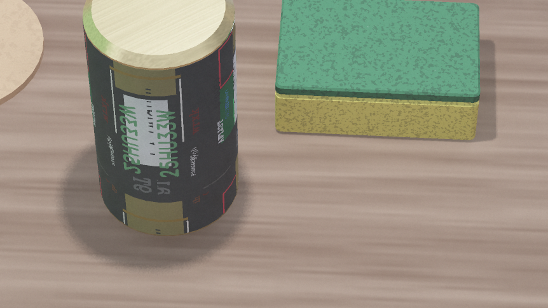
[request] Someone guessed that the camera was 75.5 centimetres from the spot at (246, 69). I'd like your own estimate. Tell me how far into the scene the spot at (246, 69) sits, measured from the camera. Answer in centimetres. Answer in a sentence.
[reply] The spot at (246, 69) is at a depth of 99.8 centimetres.
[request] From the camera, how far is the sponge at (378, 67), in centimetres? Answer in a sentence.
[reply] The sponge at (378, 67) has a depth from the camera of 95.3 centimetres.
